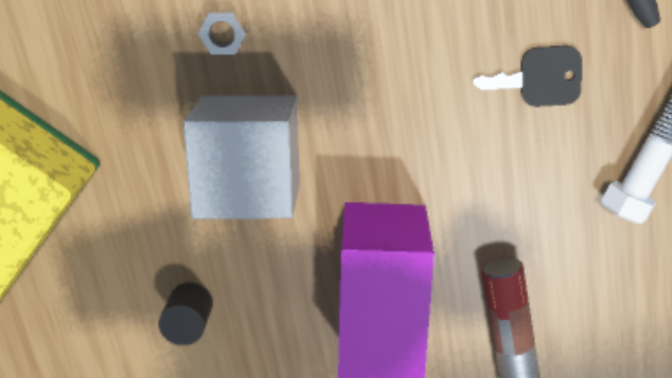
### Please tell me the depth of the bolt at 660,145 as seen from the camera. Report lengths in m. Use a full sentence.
The depth at the bolt at 660,145 is 0.333 metres.

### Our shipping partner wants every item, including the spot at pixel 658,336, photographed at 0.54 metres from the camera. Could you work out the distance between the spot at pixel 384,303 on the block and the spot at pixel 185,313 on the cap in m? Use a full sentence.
The distance from the spot at pixel 384,303 on the block to the spot at pixel 185,313 on the cap is 0.09 metres.

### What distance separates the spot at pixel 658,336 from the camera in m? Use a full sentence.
The spot at pixel 658,336 has a depth from the camera of 0.38 metres.

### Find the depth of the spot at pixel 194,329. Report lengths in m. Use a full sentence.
The depth of the spot at pixel 194,329 is 0.362 metres.

